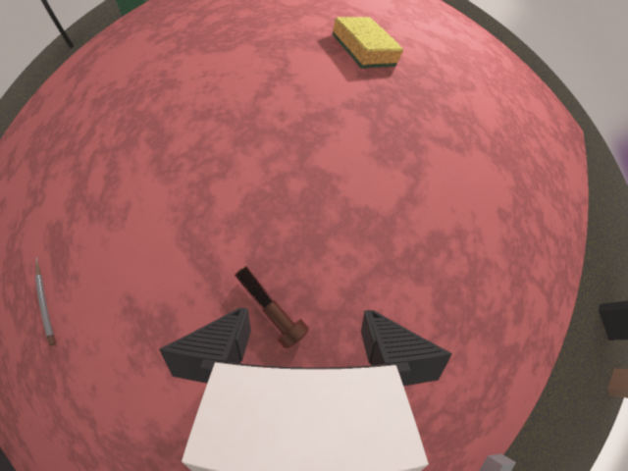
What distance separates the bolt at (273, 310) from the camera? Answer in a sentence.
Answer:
The depth is 159mm.
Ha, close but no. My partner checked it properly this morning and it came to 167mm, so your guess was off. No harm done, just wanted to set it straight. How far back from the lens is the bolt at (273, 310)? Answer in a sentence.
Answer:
No need to estimate: it's 167mm.
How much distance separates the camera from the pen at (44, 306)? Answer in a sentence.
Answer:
That's 146mm.
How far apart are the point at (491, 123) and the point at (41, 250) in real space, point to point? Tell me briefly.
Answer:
Straight line: 611mm.
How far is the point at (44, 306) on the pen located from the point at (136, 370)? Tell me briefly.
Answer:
Straight line: 144mm.
